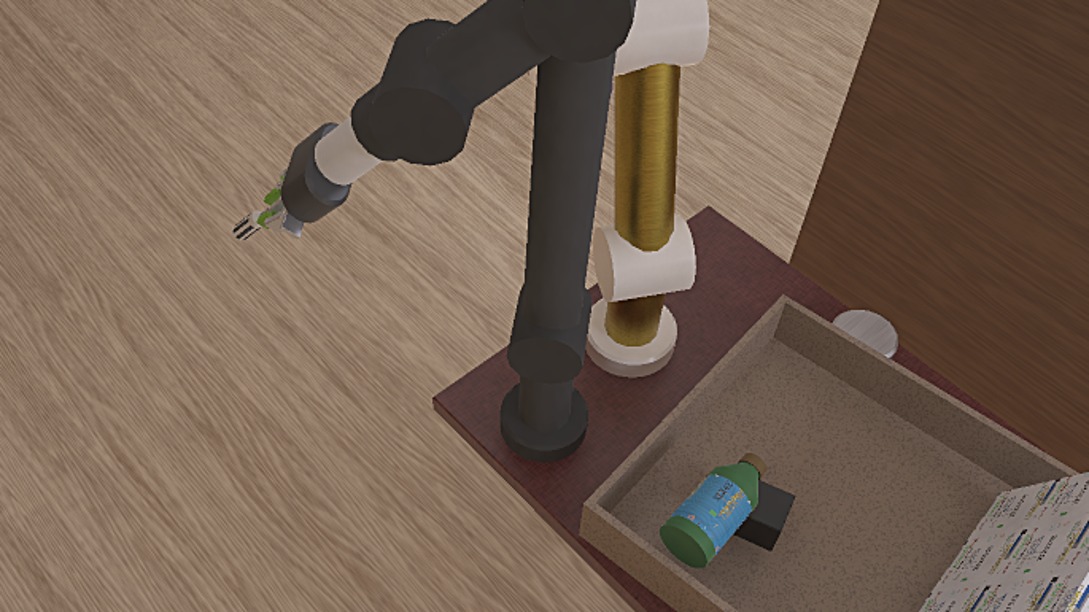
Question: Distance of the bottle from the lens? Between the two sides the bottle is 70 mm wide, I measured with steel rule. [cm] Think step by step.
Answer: Real size ≈ 7.0 cm (given)
Opposite edges: (696, 488), (739, 526)
Apparent size = sqrt((739 - 696)^2 + (526 - 488)^2) = 57 px
Focal length ≈ 1040 px
Depth = focal length * real size / apparent size = 1040 * 7.0 / 57 = 127.7 cm
